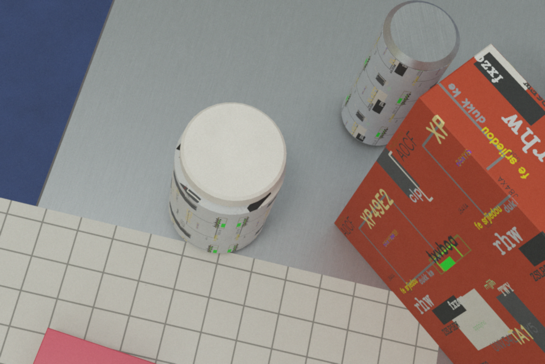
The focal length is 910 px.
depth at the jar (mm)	562
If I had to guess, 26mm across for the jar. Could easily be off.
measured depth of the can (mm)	600
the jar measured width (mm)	71
